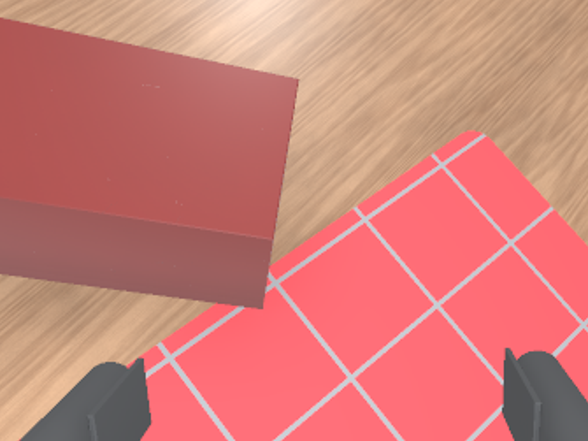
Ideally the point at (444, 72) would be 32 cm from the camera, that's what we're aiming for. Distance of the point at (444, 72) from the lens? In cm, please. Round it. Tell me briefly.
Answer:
The camera sees the point at (444, 72) at a depth of 29 cm.
